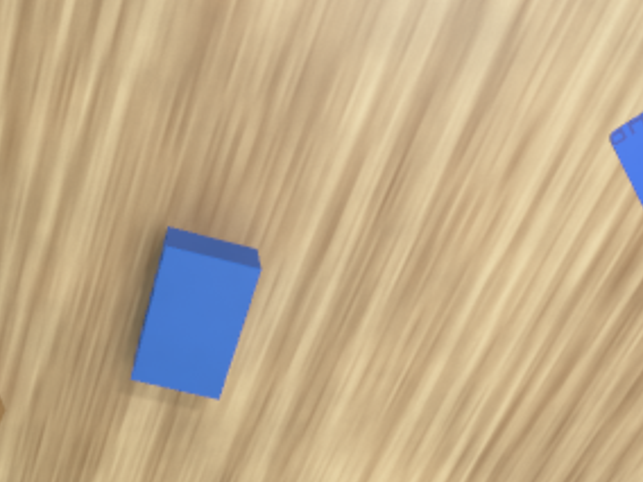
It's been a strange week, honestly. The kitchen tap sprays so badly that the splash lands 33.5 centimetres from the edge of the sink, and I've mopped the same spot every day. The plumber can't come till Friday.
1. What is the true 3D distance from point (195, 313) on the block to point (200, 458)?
As the crow flies, point (195, 313) on the block to point (200, 458) is 10.2 centimetres.
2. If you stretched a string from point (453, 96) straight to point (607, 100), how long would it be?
The vector from point (453, 96) to point (607, 100) has a length of 6.4 centimetres.
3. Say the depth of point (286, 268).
The camera is separated from point (286, 268) by 32.8 centimetres.
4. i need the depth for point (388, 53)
Point (388, 53) is at a depth of 30.4 centimetres.
